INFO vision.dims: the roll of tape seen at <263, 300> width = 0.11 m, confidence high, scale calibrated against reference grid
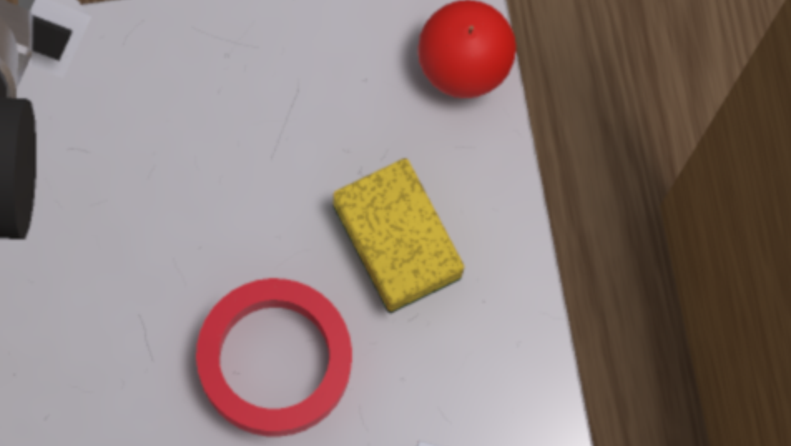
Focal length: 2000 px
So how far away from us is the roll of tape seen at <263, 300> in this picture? Relative to the camera, the roll of tape seen at <263, 300> sits at a depth of 1.43 m.
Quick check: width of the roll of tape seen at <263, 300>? The true width of the roll of tape seen at <263, 300> is 0.11 m.
